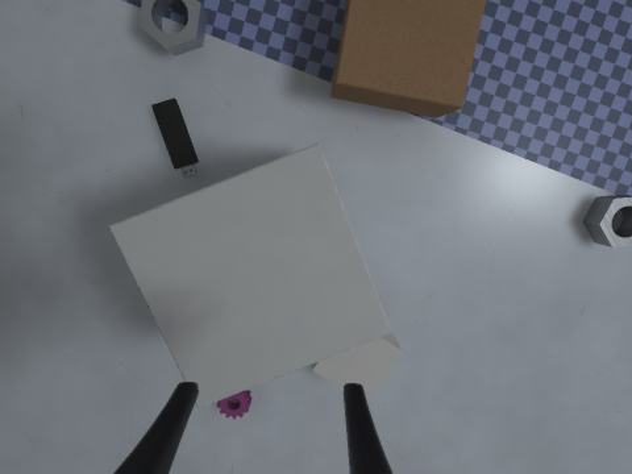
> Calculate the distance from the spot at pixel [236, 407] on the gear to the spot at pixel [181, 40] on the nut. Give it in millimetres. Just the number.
237
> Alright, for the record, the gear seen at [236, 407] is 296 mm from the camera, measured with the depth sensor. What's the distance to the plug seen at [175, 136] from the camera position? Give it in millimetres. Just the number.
264
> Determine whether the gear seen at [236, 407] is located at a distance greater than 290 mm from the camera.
Yes
